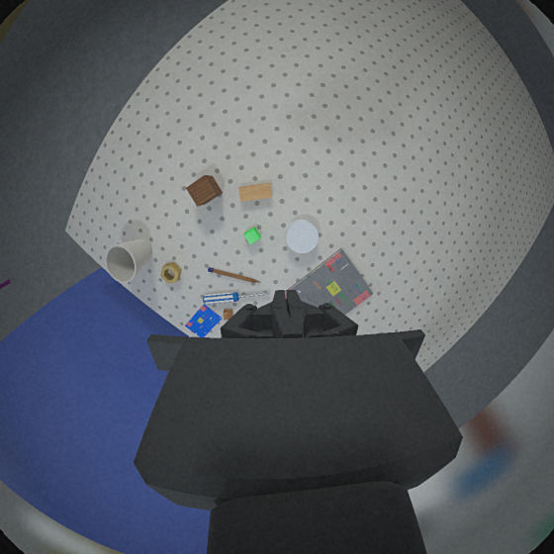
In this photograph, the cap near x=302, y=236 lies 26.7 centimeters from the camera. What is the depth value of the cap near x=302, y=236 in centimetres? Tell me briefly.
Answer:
26.7 centimeters.
